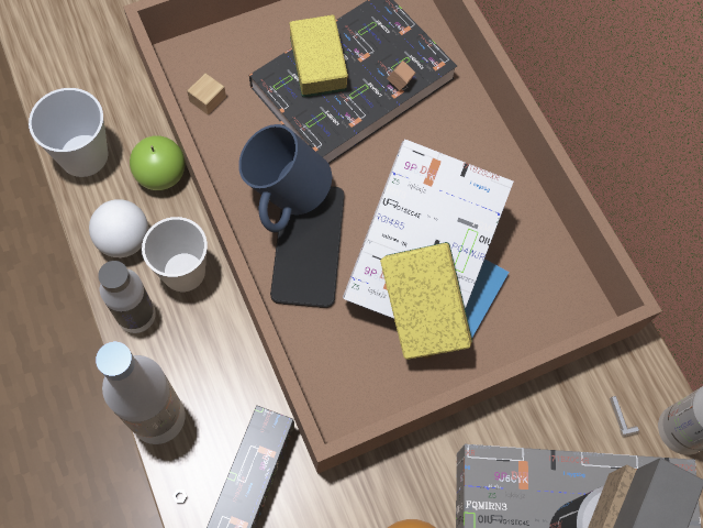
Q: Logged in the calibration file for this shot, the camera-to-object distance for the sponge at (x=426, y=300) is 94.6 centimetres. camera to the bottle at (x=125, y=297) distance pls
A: 91.4 centimetres
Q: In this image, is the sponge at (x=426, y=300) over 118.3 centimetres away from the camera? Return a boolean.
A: false
